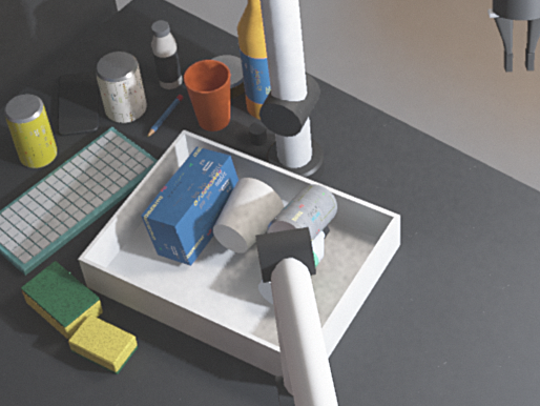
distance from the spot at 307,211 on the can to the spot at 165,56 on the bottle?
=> Roughly 0.48 metres in a straight line.
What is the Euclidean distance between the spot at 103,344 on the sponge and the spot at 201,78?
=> I'd say 0.53 metres.
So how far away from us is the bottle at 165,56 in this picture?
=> Estimated at 2.21 metres.
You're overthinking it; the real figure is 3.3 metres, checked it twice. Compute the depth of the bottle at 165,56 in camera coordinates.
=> That's 3.3 metres.
